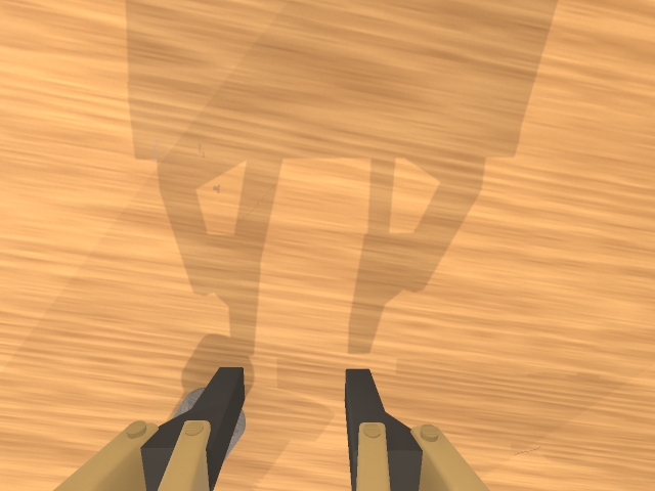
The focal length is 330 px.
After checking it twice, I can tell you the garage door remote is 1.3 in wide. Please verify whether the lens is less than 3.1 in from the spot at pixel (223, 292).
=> No.
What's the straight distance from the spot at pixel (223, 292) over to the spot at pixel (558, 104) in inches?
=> 5.2
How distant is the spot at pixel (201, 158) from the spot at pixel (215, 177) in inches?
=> 0.3
